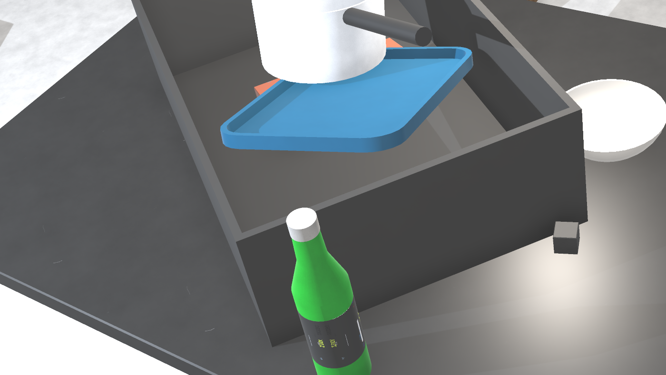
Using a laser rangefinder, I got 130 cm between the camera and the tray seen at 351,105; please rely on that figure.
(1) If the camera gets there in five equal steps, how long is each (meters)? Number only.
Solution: 0.26
